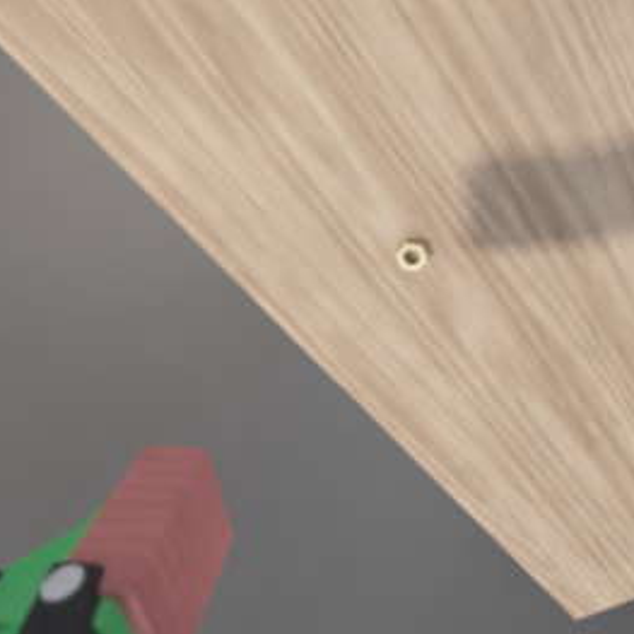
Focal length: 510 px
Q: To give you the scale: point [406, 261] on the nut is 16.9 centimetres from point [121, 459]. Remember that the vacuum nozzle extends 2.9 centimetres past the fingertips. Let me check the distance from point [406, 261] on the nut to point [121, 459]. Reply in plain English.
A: I get 16.9 centimetres.
